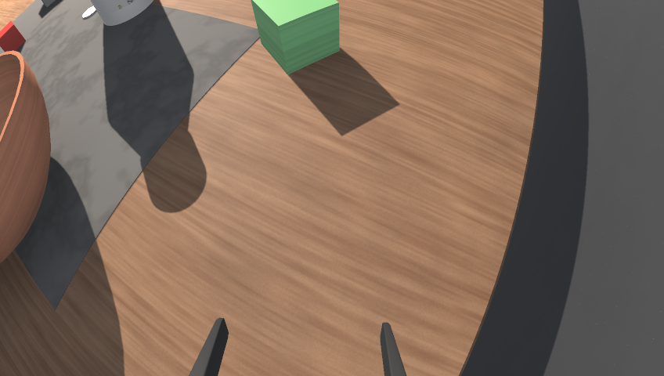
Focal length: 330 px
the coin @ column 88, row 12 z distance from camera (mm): 257
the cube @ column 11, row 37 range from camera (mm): 239
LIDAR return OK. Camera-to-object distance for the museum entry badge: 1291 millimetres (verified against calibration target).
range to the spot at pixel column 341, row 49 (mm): 206
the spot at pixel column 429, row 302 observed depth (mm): 139
